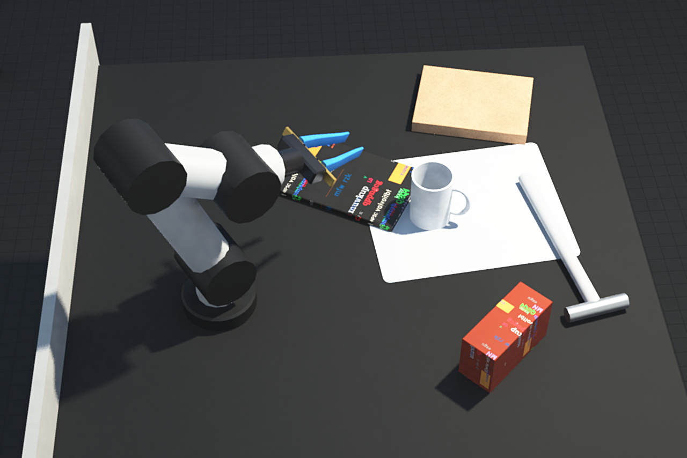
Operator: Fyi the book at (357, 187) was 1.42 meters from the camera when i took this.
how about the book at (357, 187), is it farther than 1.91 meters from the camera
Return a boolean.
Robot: false
